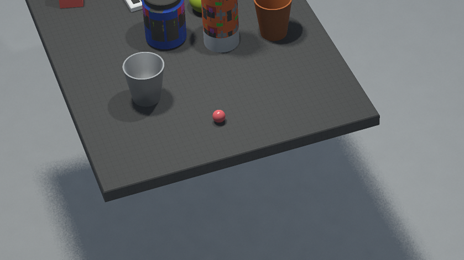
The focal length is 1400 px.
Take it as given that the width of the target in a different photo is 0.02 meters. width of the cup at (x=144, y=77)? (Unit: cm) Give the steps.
Depth ≈ 280.3 cm
Opposite edges: (126, 79), (162, 79)
Apparent span = 162 - 126 = 36 px
Actual span = depth × apparent span / focal length = 280.3 × 36 / 1400 = 7.2 cm
